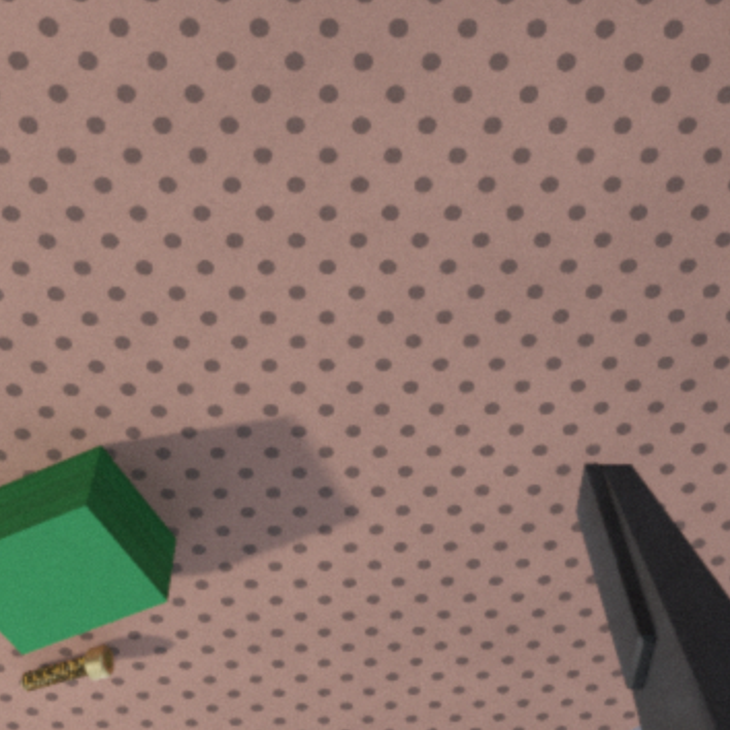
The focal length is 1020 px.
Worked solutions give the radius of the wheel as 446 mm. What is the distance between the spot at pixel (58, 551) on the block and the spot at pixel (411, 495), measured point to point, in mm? 93 mm
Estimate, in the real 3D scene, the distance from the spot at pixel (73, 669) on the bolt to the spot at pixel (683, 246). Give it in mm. 212 mm
